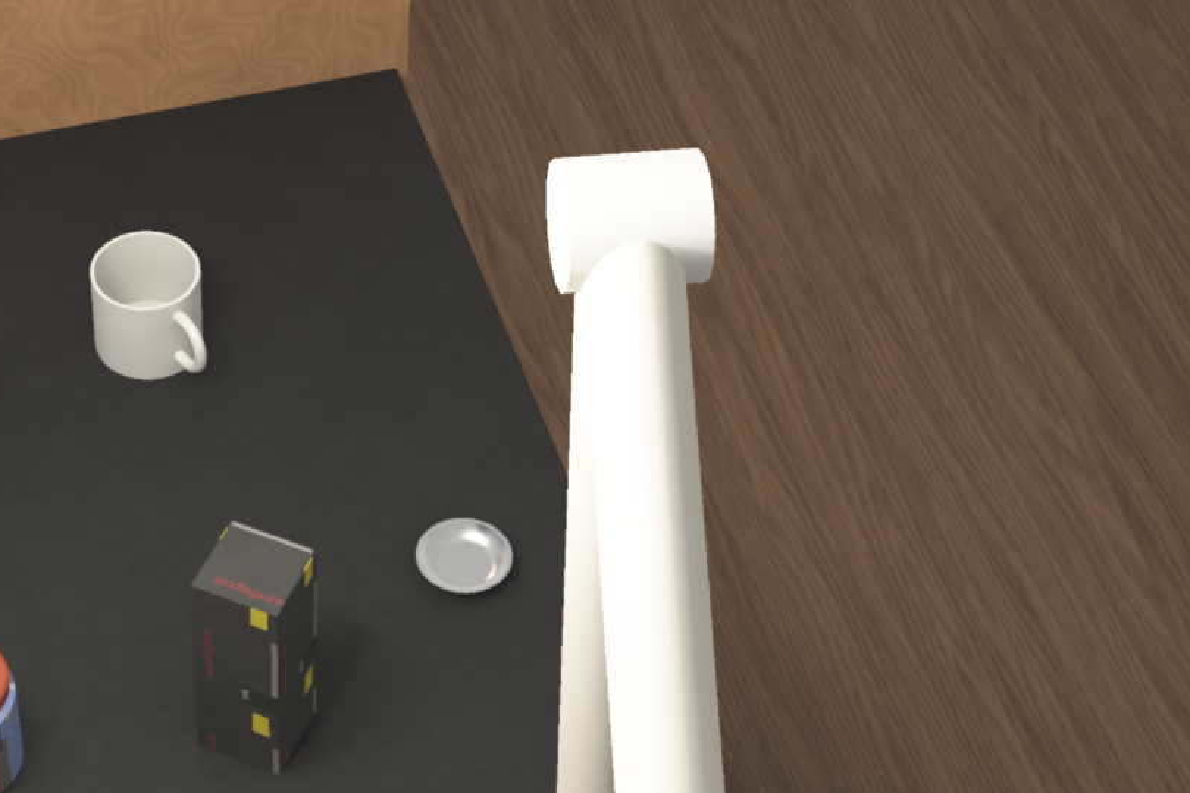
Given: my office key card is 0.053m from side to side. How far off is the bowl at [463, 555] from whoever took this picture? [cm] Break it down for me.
Actual size: about 7.6 cm
Edge pixels: (416, 555), (511, 555)
Size in the image = 511 - 416 = 95 px
Focal length: about 3200 px
Distance from the camera = focal length * actual size / size in the image = 3200 * 7.6 / 95 = 256.0 cm
